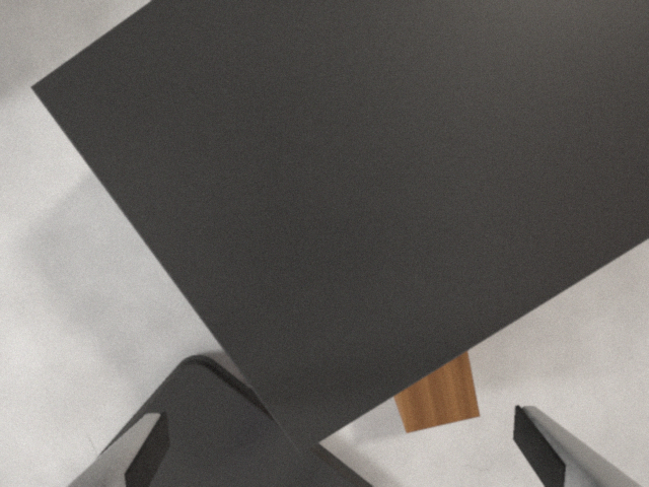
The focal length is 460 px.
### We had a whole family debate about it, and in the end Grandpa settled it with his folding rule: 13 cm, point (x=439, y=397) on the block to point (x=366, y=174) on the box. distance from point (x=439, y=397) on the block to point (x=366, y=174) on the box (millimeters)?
130 millimeters.

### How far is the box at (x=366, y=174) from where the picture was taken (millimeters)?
About 146 millimeters.

